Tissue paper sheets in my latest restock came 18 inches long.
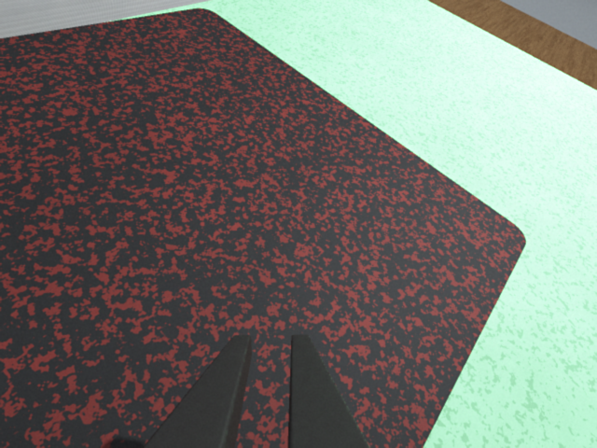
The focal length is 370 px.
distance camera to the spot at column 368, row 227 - 9 inches
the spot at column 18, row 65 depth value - 10 inches
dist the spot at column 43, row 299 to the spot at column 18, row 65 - 7 inches
